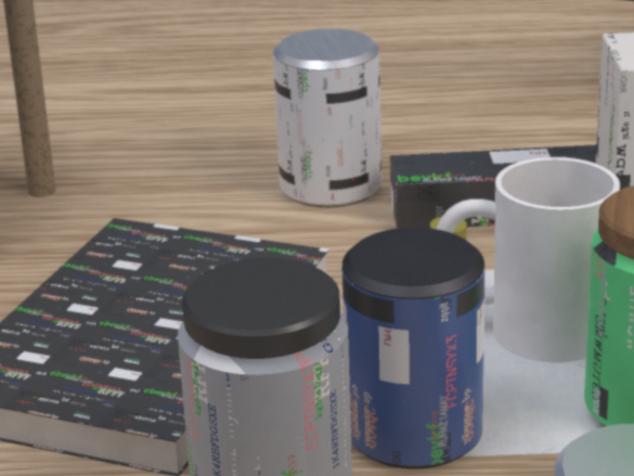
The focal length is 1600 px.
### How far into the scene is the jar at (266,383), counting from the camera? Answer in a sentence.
Relative to the camera, the jar at (266,383) sits at a depth of 0.718 meters.

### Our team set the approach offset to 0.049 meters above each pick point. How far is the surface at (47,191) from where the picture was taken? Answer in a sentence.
Measured from the camera, the surface at (47,191) is 1.159 meters away.

